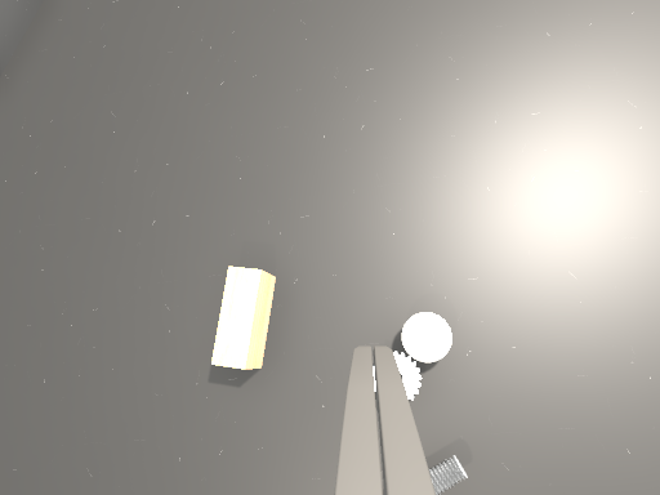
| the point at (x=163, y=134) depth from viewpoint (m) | 0.52 |
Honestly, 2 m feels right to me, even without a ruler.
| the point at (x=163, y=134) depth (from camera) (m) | 0.52 |
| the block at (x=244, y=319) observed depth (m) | 0.408 |
